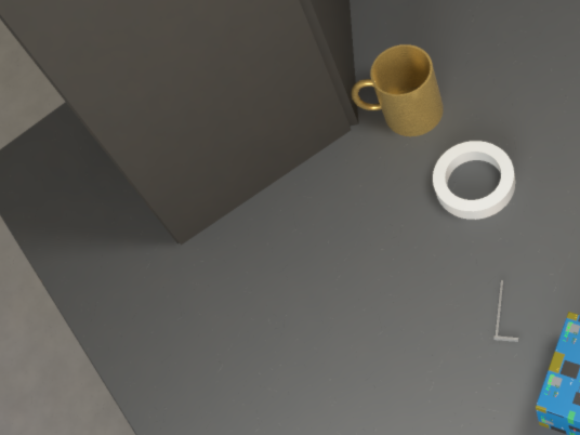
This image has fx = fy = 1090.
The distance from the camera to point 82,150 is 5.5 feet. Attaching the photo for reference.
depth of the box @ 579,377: 4.1 feet
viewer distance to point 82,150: 5.5 feet
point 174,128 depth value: 4.5 feet
